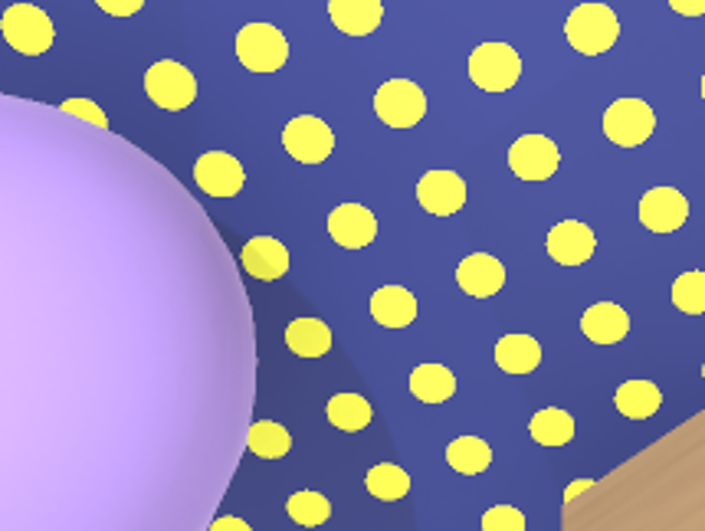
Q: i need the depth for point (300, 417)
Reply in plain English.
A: The camera depth at point (300, 417) is 15.2 centimetres.
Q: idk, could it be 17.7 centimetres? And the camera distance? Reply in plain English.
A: Along the camera's viewing axis, point (300, 417) is 15.2 centimetres out.
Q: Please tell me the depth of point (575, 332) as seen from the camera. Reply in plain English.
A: Along the camera's viewing axis, point (575, 332) is 13.8 centimetres out.
